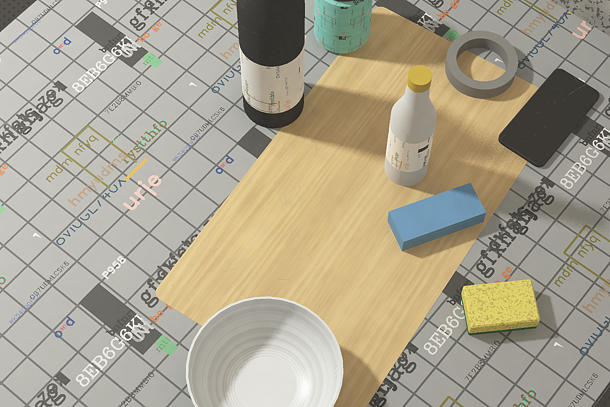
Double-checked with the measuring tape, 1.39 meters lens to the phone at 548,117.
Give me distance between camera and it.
1.39 meters
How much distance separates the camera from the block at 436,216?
1.31 meters
